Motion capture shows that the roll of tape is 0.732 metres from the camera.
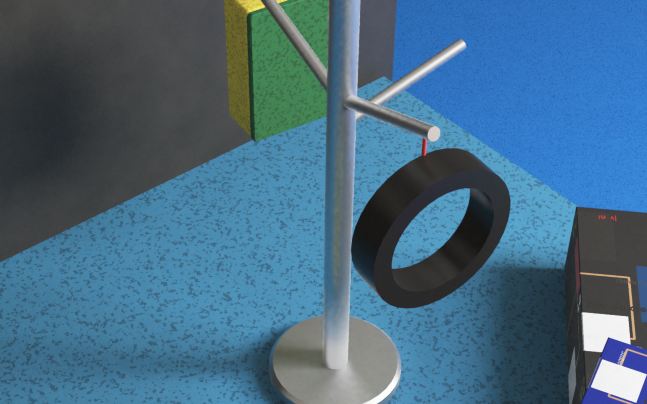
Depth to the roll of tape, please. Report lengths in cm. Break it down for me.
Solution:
Depth ≈ 73.2 cm (your figure)
Answer: 73.2 cm
